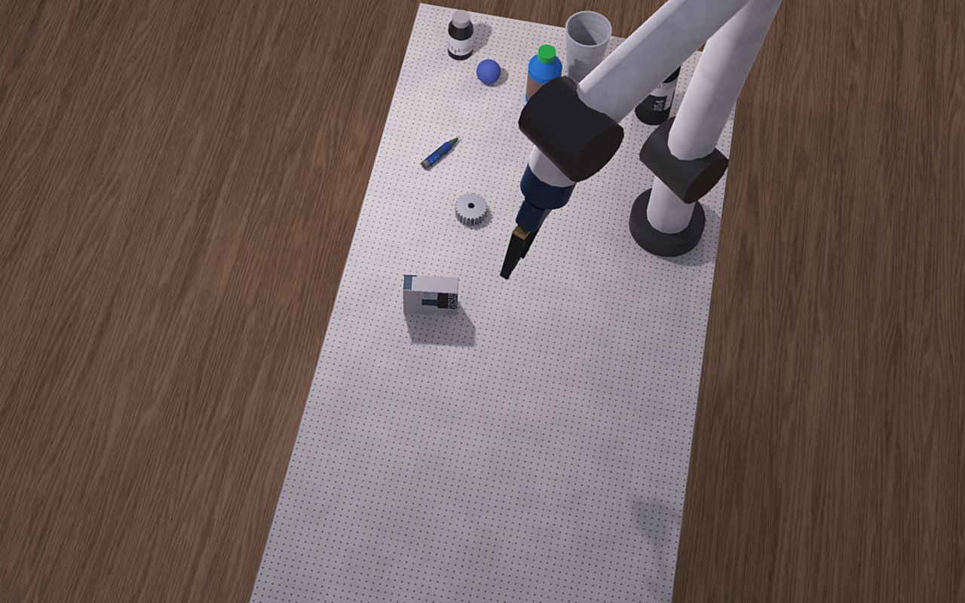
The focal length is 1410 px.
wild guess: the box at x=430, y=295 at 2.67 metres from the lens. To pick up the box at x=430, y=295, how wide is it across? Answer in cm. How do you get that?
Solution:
Distance ≈ 216.7 cm
Opposite edges: (403, 293), (456, 296)
Size in the image = √((456 − 403)² + (296 − 293)²) = 53 px
Physical size = distance × size in the image ÷ focal length = 216.7 × 53 ÷ 1410 = 8.1 cm
